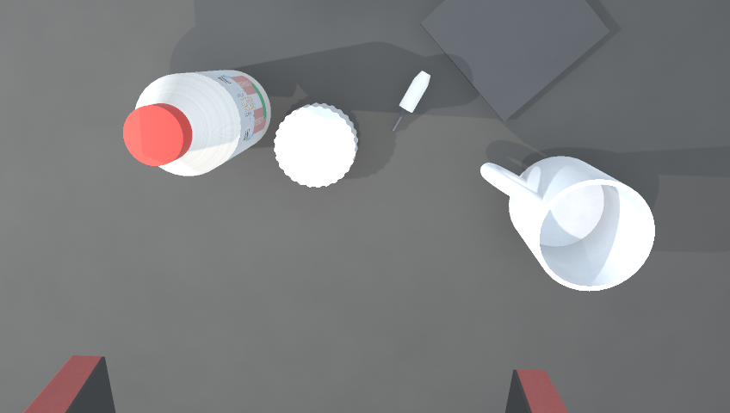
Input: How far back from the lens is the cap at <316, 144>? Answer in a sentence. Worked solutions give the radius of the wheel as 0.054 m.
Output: In camera coordinates, the cap at <316, 144> has a depth of 0.381 m.
